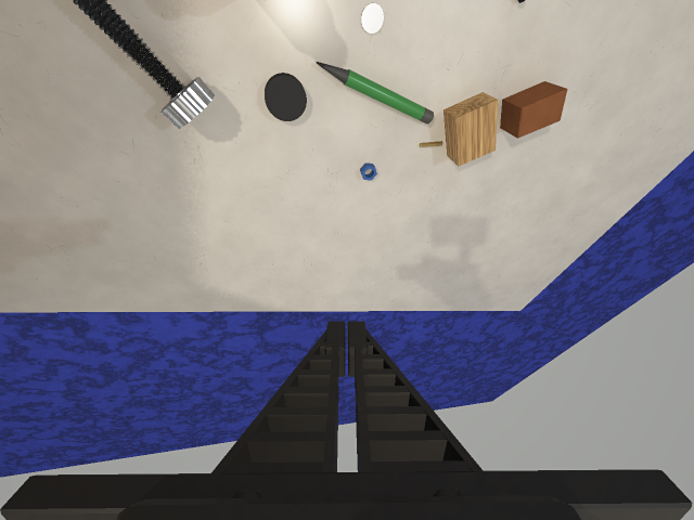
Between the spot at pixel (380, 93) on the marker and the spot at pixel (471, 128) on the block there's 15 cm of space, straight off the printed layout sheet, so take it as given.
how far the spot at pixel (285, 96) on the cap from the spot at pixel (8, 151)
35.1 cm

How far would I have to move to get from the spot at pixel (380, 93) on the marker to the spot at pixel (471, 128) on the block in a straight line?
15 cm

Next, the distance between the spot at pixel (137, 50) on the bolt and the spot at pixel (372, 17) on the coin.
26.1 cm

